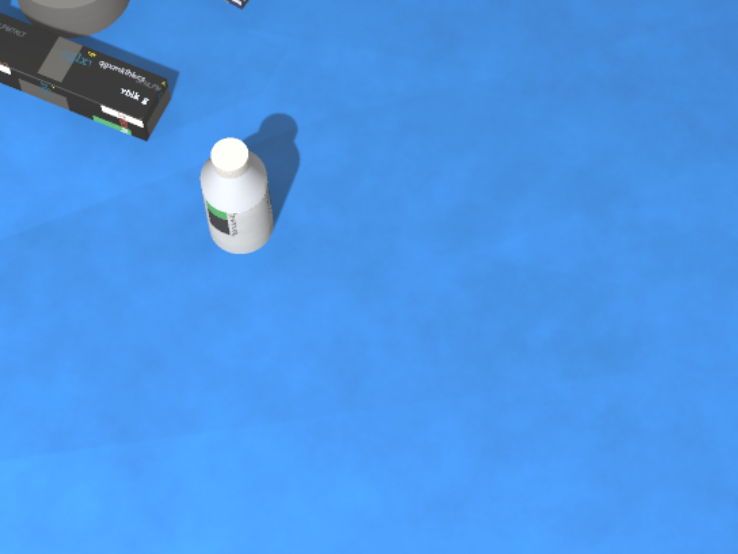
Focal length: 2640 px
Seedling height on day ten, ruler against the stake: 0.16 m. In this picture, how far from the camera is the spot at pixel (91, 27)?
2.3 m

